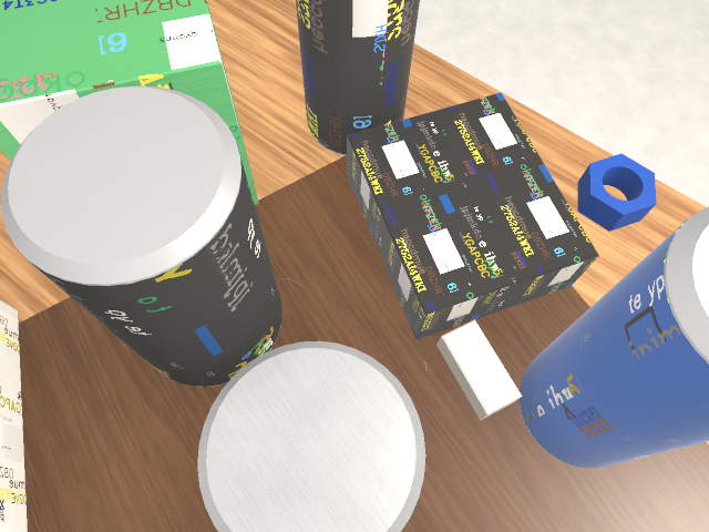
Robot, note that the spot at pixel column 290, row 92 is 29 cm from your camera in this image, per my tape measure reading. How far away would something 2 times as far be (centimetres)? 58
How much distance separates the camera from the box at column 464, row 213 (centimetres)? 22.4
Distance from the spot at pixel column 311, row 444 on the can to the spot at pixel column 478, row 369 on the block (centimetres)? 7.1
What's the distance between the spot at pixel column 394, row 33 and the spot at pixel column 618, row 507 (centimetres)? 19.3
